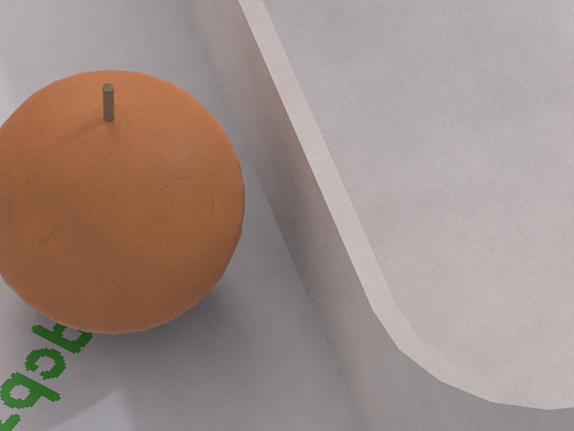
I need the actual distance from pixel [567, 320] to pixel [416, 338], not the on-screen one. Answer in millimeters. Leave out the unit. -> 69
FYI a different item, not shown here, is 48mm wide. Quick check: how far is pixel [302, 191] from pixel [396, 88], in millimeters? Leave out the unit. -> 70
